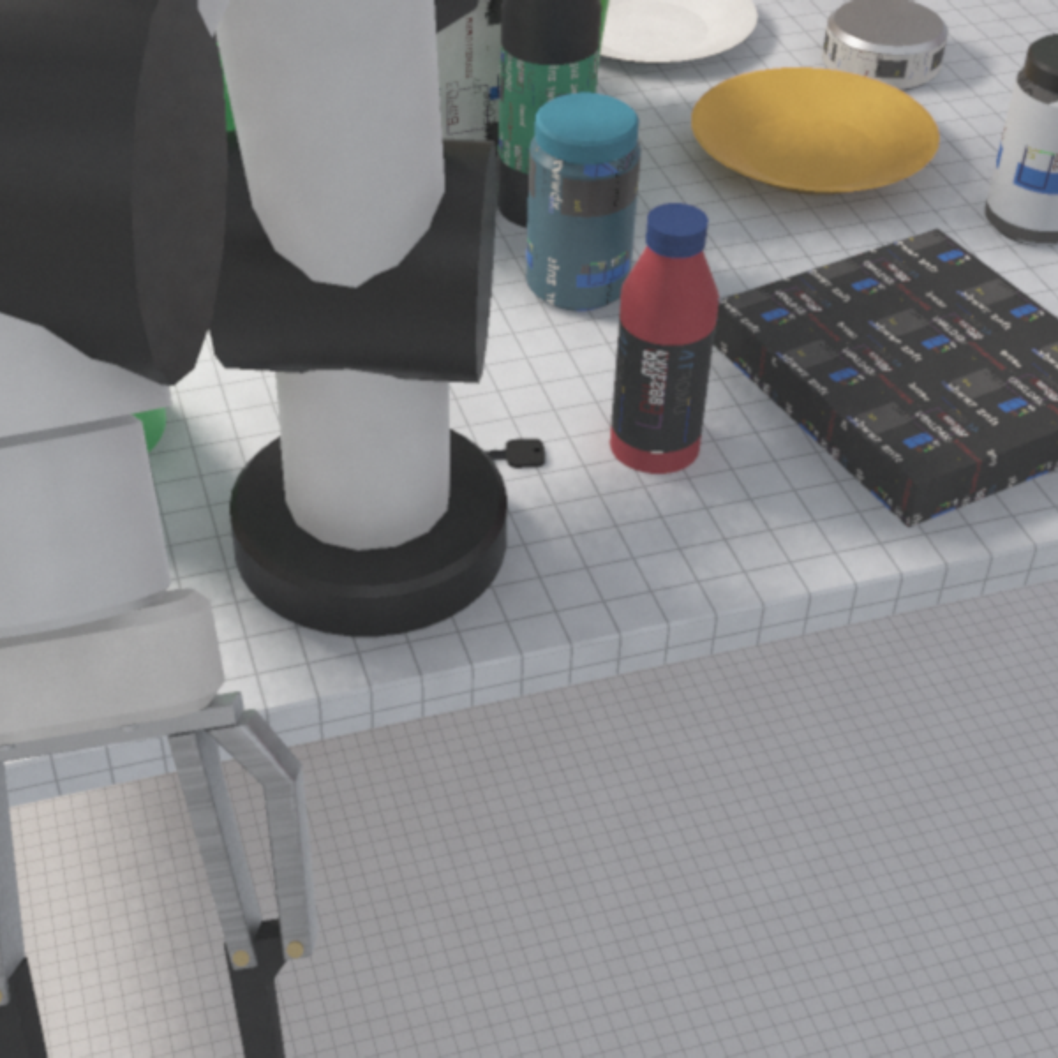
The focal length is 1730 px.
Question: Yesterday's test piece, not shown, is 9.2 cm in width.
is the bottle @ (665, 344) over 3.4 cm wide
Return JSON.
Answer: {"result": true}

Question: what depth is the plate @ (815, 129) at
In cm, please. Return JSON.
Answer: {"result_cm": 119}

